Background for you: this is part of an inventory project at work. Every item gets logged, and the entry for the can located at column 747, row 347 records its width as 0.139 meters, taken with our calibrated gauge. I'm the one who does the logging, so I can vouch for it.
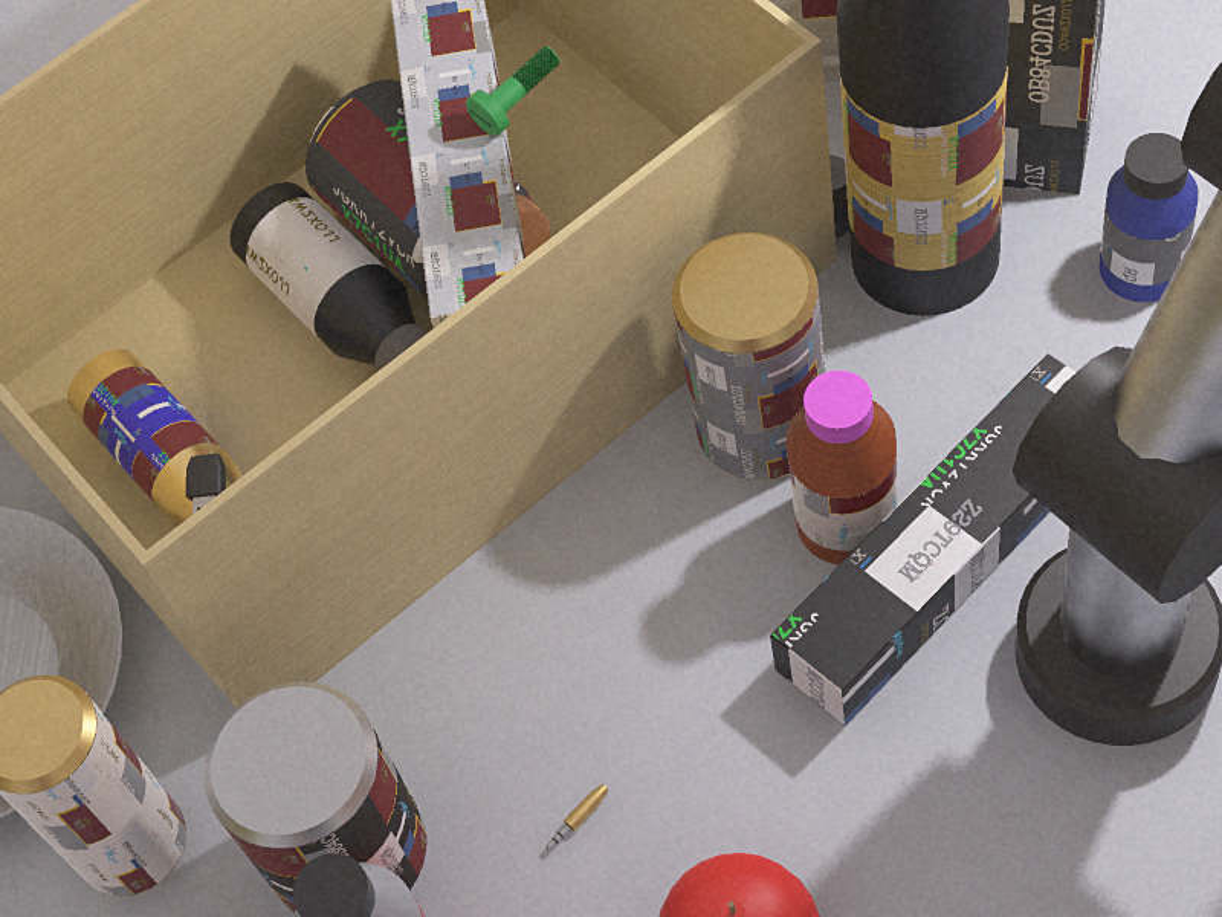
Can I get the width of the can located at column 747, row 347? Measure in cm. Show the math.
True size ≈ 13.9 cm (your figure)
There's nothing to calculate: the width is 13.9 cm.
